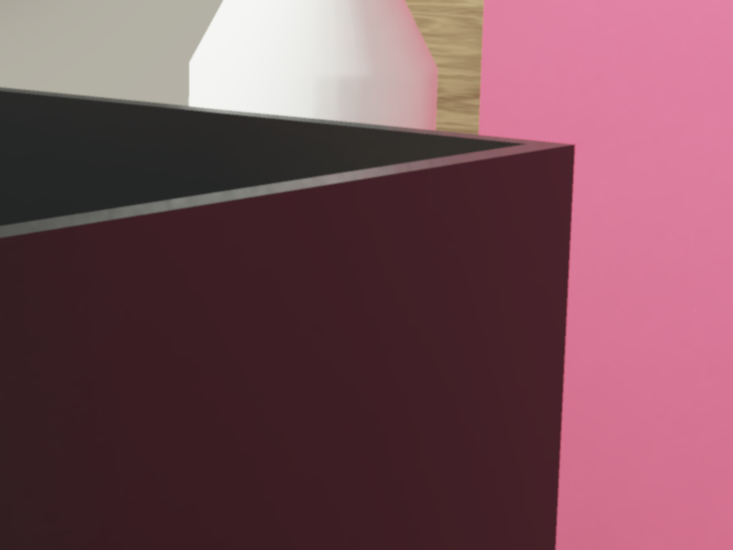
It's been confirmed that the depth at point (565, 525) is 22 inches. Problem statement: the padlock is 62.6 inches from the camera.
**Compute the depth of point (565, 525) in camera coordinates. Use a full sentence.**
The distance between the lens and point (565, 525) is 22 inches.

